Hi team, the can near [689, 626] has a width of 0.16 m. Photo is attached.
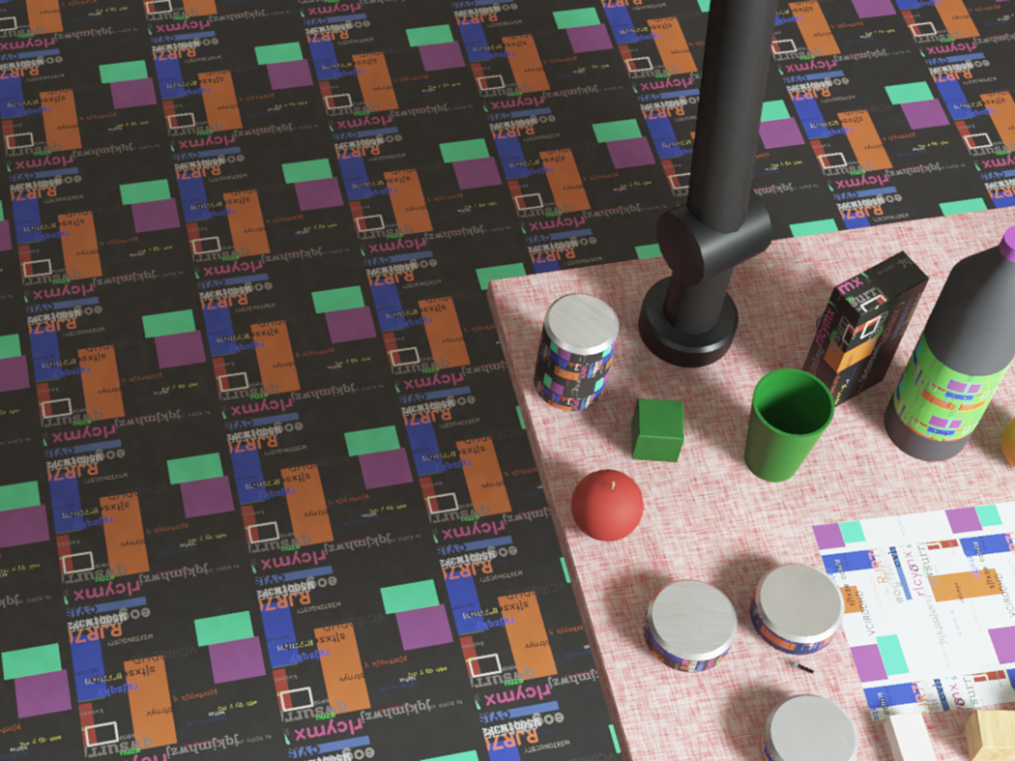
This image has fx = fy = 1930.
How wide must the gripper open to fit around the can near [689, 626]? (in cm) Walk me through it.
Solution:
Actual size ≈ 16.0 cm (as stated)
So the width is 16.0 cm.
